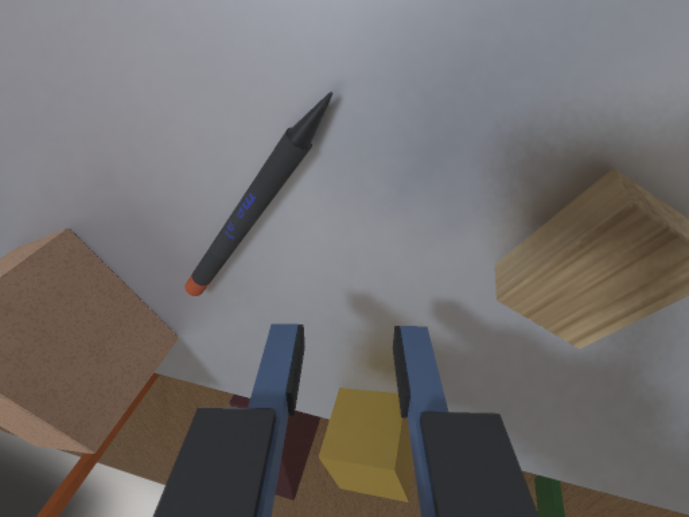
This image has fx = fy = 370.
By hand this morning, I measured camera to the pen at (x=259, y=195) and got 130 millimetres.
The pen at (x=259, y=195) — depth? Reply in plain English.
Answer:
The camera is 130 millimetres from the pen at (x=259, y=195).
